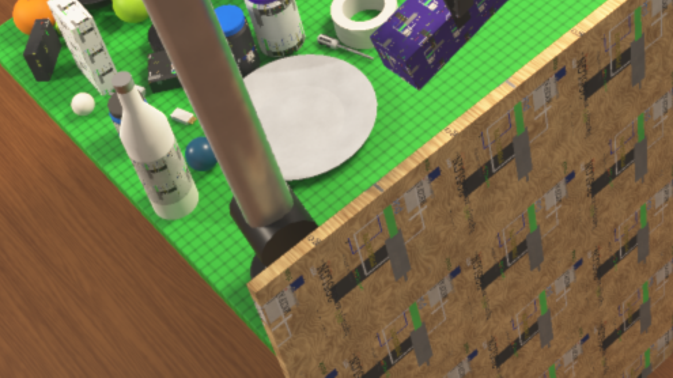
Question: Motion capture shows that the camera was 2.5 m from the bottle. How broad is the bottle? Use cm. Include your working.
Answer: Depth ≈ 250.0 cm (as stated)
Endpoints: (128, 155), (171, 135)
Apparent size = √((171 - 128)² + (155 - 135)²) = 47 px
Focal length ≈ 1340 px
Physical size = depth · apparent size / focal length = 250.0 · 47 / 1340 = 8.8 cm
